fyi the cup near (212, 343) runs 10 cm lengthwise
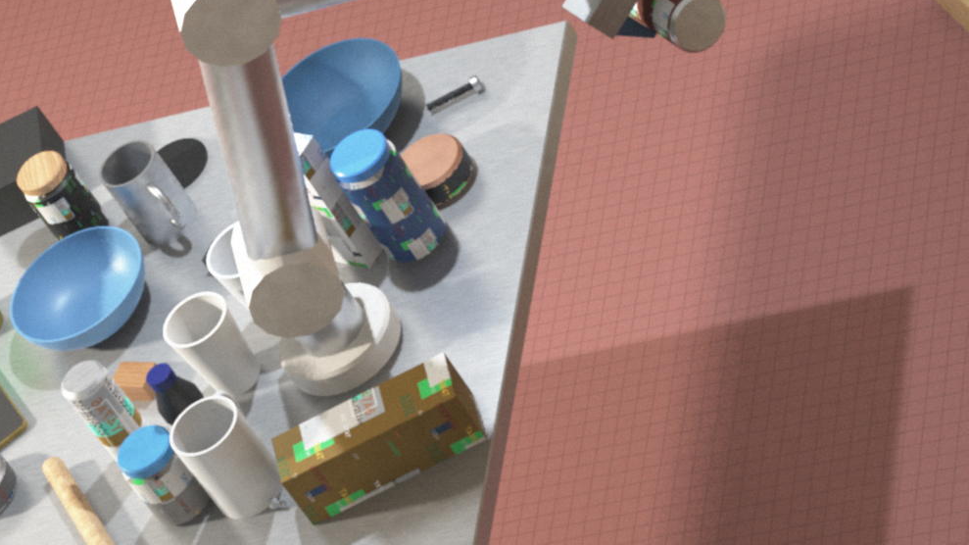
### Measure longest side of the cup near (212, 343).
10 cm

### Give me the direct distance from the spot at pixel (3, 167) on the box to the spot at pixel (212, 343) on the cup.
Approximately 46 cm

